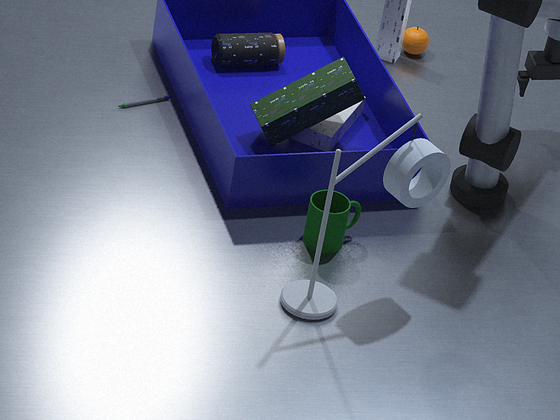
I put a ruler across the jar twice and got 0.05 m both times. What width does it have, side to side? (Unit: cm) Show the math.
Actual size = 5.0 cm (your figure)
Answer: 5.0 cm
